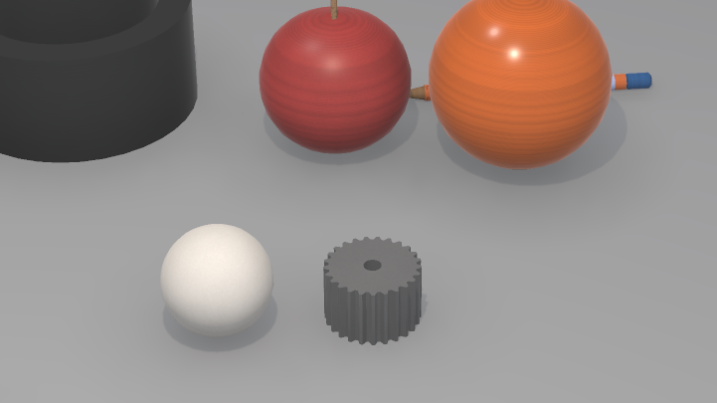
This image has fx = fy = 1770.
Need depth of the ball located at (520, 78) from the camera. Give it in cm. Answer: approx. 66.8 cm
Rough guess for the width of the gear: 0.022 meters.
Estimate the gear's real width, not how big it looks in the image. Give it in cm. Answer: approx. 3.4 cm
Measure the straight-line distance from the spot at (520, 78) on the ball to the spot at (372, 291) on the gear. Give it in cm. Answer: approx. 11 cm
